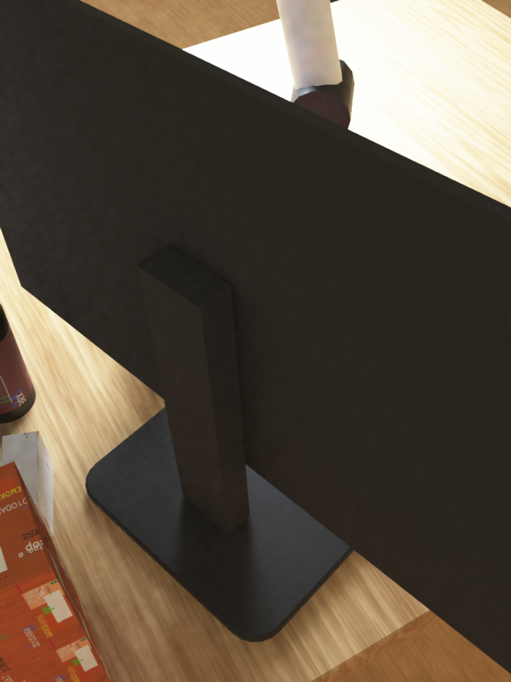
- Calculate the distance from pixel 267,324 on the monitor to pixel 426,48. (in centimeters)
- 85.4 centimeters
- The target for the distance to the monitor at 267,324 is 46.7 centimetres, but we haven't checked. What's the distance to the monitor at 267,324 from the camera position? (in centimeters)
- 47.1 centimeters
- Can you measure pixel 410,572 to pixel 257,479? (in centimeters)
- 19.9 centimeters
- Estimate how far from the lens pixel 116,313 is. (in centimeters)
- 62.8 centimeters
